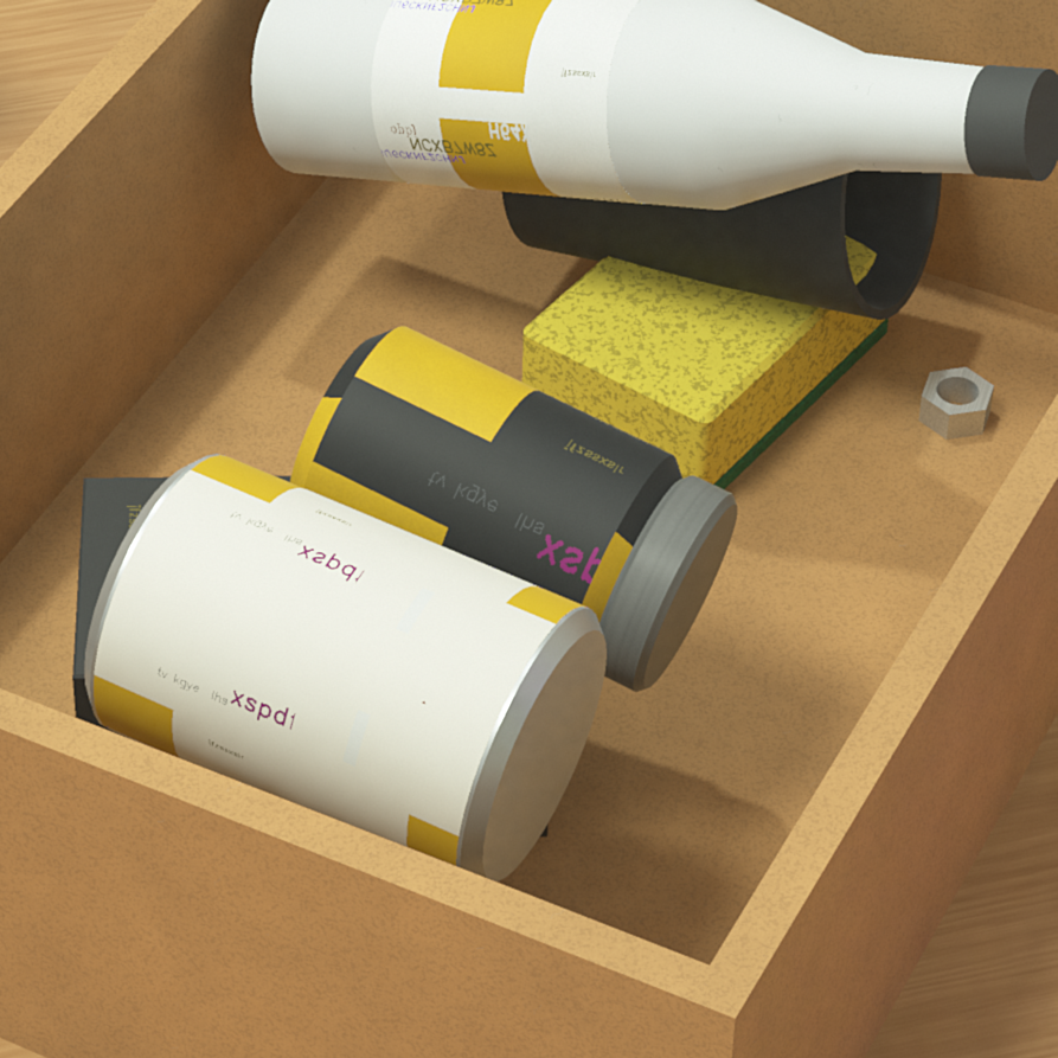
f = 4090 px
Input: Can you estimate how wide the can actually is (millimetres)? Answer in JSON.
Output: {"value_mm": 71}
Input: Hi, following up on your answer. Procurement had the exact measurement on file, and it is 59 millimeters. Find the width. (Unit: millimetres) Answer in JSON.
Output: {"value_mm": 59}
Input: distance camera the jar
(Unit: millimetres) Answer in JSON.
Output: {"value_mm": 855}
